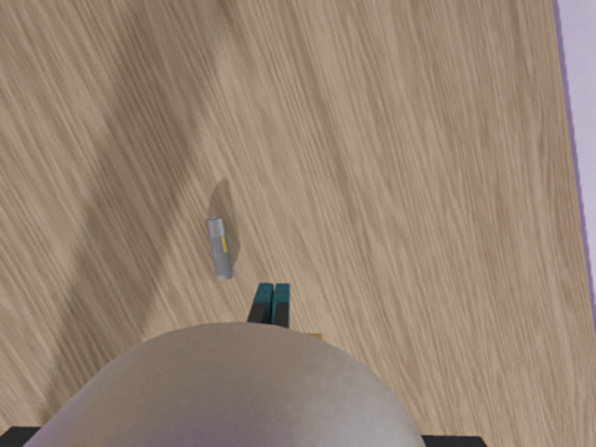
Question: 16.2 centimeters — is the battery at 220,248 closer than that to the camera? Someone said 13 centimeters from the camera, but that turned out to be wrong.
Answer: No.

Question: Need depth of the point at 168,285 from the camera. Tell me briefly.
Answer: Around 25.8 centimeters.

